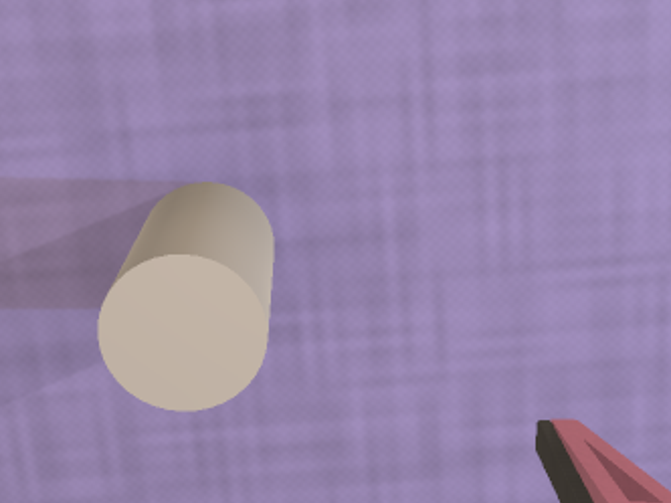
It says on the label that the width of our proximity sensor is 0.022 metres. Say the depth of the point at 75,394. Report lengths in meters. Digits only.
0.245

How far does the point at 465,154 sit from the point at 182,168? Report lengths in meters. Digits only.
0.069

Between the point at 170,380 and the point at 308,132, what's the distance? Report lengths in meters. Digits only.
0.071

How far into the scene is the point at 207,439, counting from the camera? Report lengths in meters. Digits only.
0.251

